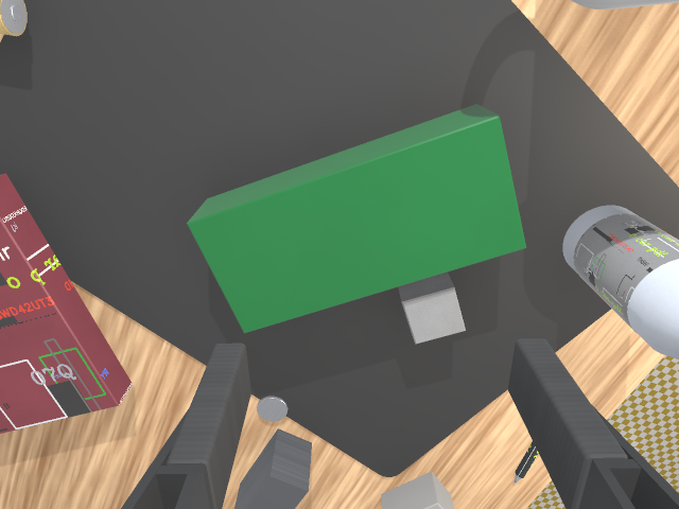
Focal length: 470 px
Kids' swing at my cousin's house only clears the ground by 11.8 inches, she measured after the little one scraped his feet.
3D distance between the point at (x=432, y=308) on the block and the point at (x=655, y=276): 4.2 inches
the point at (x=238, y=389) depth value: 4.8 inches
